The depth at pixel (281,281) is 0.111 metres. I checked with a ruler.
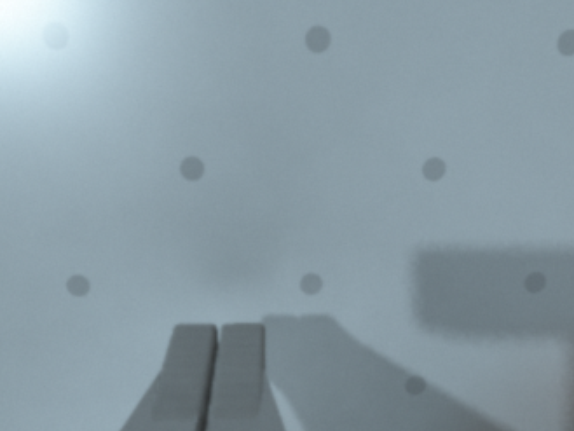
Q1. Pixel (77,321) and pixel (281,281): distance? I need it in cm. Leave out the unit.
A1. 5

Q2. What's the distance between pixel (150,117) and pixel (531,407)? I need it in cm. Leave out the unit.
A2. 12

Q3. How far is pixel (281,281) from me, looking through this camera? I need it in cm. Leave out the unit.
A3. 11.1

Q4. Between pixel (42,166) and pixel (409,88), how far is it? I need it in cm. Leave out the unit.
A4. 8.3

